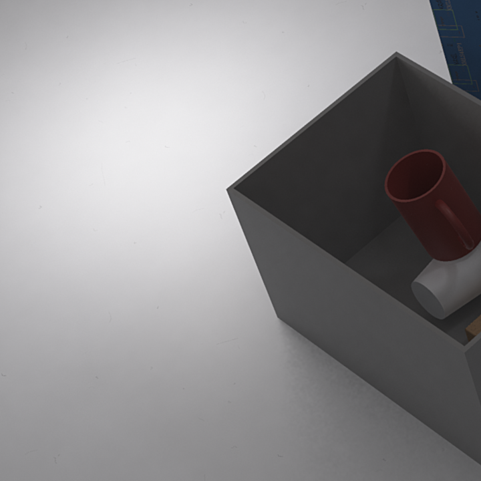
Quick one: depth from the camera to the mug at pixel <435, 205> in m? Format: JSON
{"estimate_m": 2.36}
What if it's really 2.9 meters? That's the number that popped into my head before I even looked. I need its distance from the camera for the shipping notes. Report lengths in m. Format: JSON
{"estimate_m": 2.36}
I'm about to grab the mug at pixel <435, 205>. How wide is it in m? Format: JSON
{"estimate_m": 0.07}
